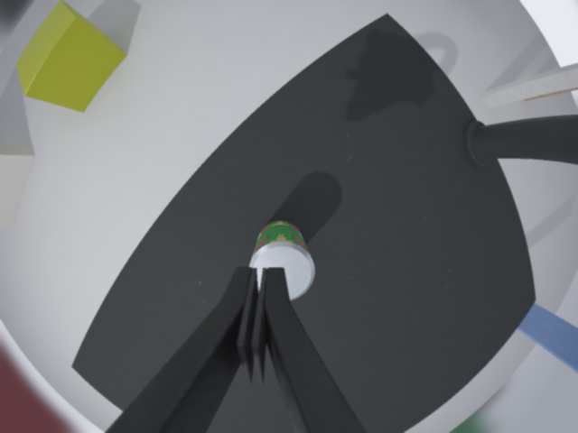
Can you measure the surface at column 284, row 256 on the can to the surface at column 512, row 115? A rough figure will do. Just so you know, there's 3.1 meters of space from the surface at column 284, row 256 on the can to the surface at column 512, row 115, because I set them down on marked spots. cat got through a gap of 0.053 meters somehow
3.1 meters.
